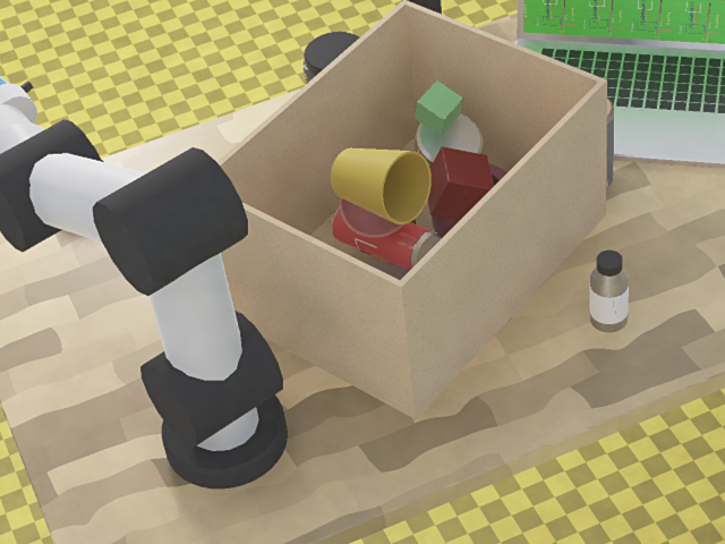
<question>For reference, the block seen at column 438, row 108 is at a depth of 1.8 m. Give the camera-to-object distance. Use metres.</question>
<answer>1.8 m</answer>
